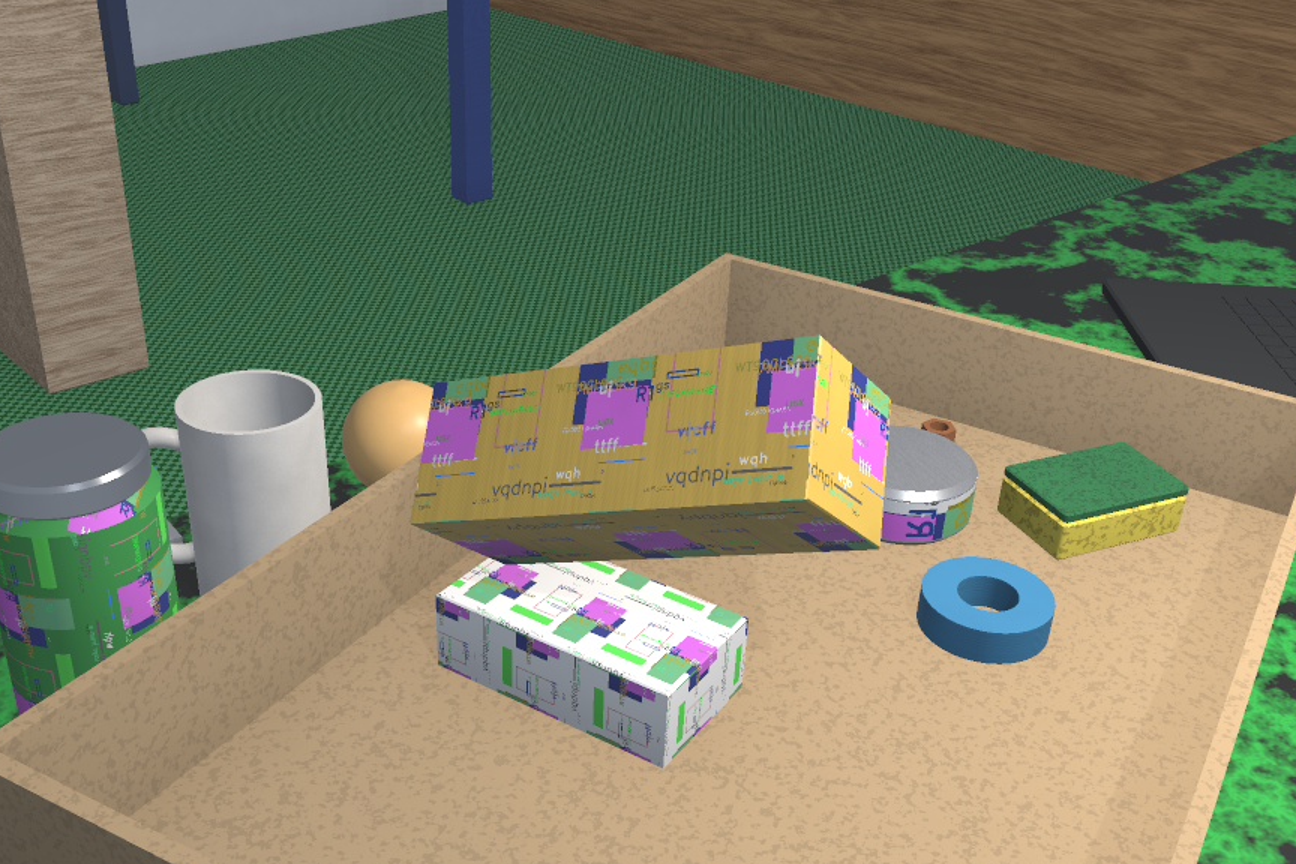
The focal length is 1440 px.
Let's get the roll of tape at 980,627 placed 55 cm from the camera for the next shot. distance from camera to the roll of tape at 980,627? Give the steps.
Real size ≈ 6.6 cm
Edges: (920, 595), (1050, 624)
Apparent size = √((1050 − 920)² + (624 − 595)²) = 133 px
Depth = focal length × real size / apparent size = 1440 × 6.6 / 133 = 71.5 cm
